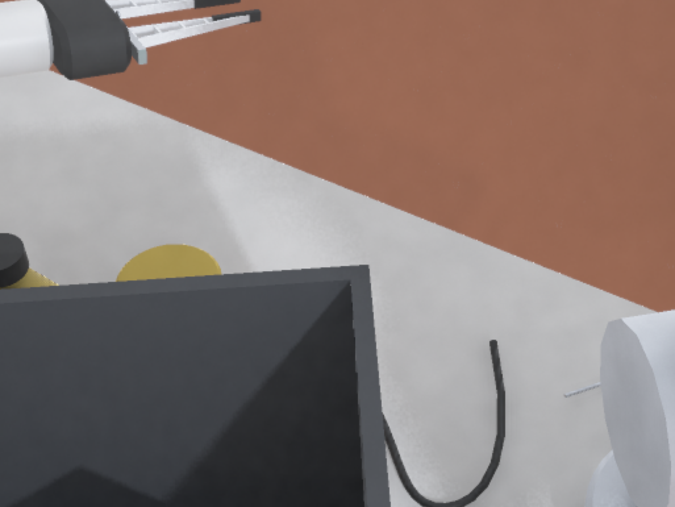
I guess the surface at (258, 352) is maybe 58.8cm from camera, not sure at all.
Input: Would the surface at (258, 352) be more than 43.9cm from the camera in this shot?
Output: Yes.
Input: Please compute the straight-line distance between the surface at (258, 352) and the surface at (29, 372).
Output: 11.9cm.
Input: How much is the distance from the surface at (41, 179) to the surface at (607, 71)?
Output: 179.1cm.
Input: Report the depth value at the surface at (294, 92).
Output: 259cm.
